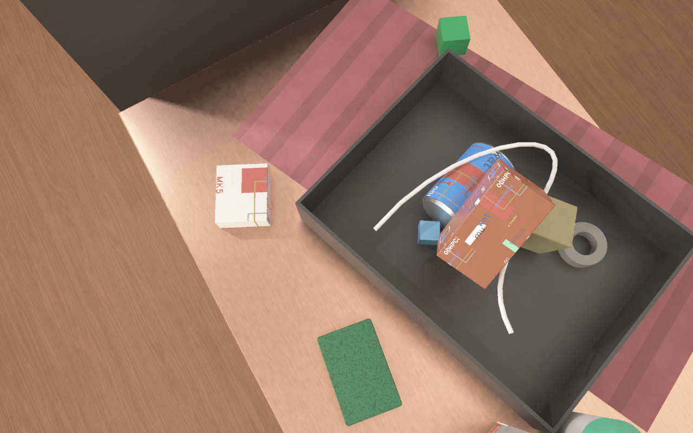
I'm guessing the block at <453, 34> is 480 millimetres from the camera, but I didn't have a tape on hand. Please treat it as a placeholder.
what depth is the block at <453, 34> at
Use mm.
782
